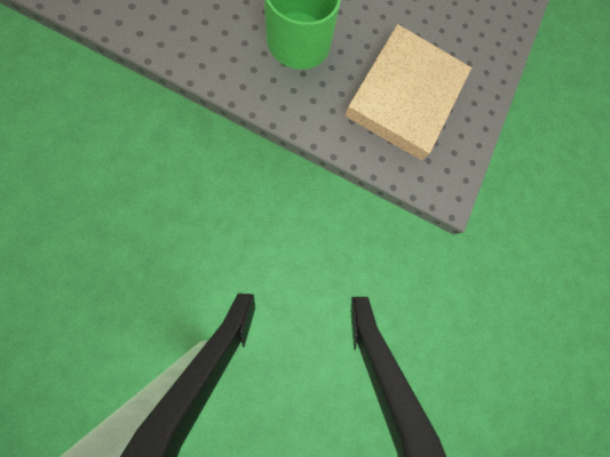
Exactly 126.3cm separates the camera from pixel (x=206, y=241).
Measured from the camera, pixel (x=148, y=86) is 134.4cm away.
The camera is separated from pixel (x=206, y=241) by 126.3cm.
